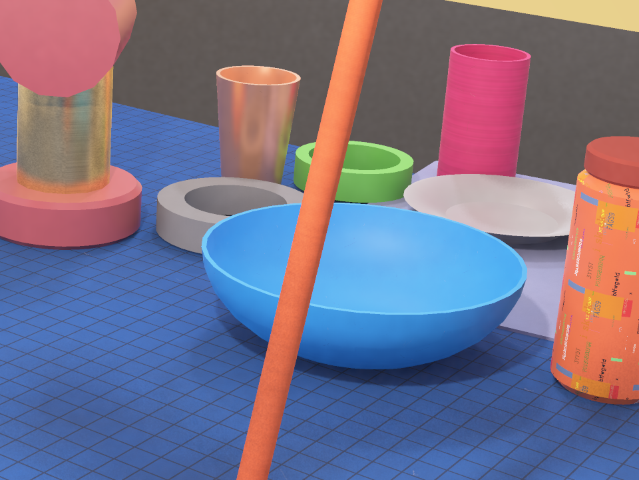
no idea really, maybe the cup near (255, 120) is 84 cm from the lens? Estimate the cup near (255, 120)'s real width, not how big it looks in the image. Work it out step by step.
Depth ~ 117.1 cm
Endpoints: (218, 118), (290, 127)
Size in the image = sqrt((290 - 218)**2 + (127 - 118)**2) = 73 px
Focal length ~ 1480 px
Physical size = depth * size in the image / focal length = 117.1 * 73 / 1480 = 5.8 cm
